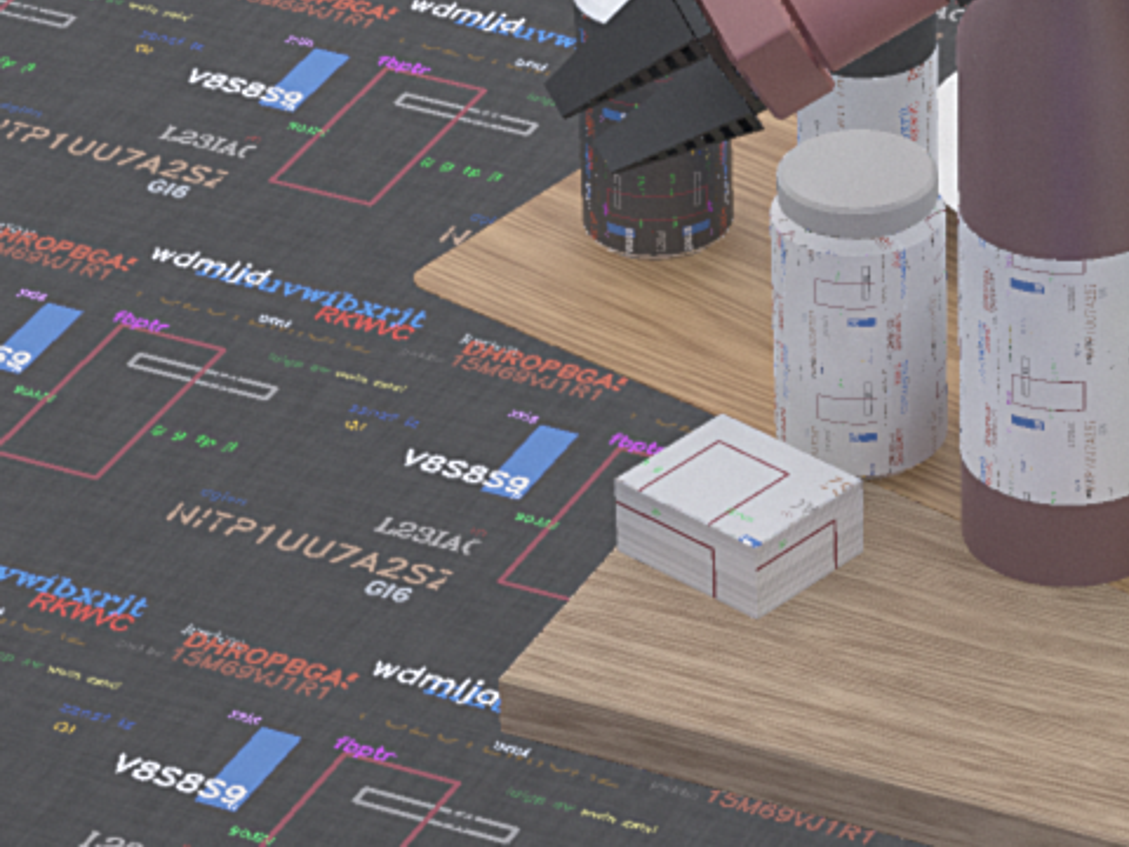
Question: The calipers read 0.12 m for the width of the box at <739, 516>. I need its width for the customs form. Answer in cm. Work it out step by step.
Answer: True size = 12.0 cm, as given
No estimate is needed, so the answer is 12.0 cm.
